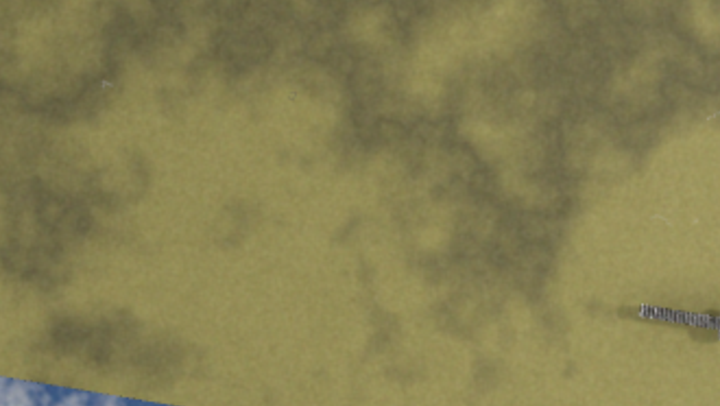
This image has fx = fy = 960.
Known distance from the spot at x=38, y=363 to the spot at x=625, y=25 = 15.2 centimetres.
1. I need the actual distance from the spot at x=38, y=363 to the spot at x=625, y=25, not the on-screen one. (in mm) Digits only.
152
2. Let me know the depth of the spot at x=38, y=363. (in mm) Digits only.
226
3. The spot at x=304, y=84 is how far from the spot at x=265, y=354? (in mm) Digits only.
61
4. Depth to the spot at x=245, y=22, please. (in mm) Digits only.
216
